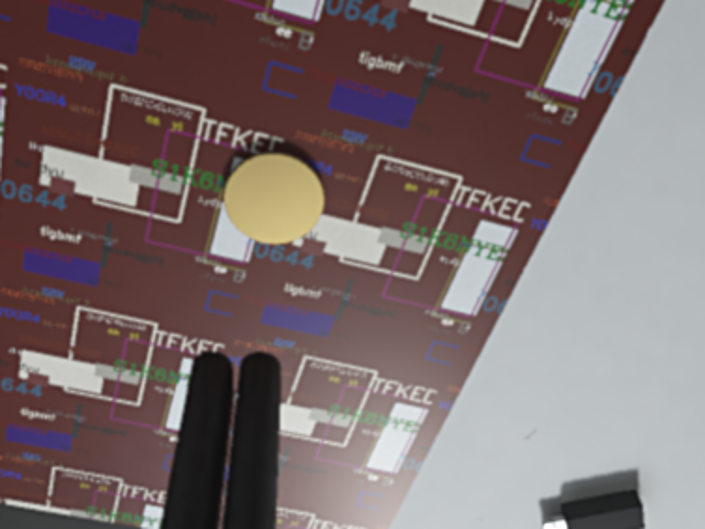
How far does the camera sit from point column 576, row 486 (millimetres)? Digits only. 243
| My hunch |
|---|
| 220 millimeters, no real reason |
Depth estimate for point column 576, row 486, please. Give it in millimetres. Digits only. 243
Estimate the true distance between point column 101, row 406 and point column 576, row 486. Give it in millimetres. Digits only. 146
